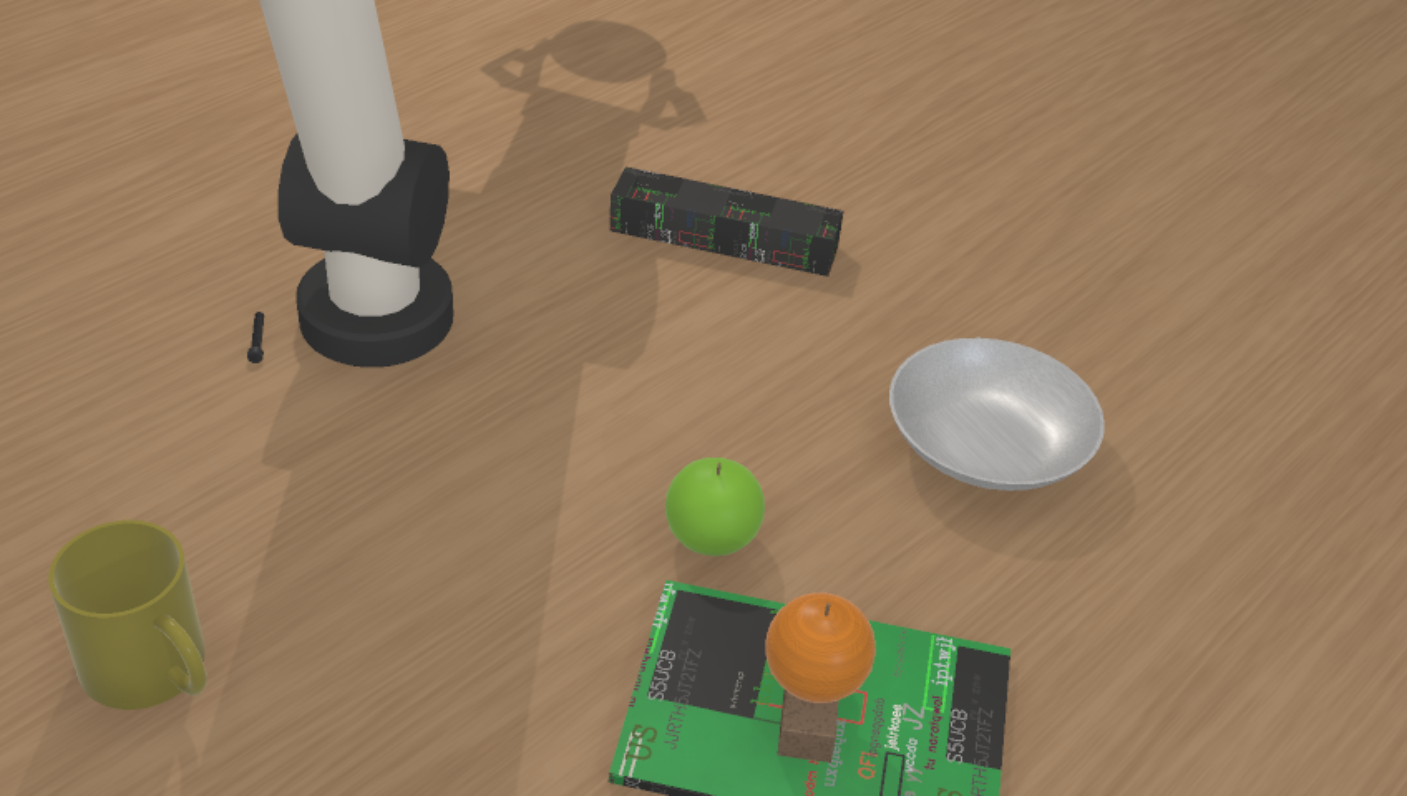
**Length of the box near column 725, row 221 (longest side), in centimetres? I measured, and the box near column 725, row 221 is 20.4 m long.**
That 20.4 m doesn't fit this picture. I'd estimate 20.4 centimeters.

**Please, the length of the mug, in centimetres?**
11.9 centimeters

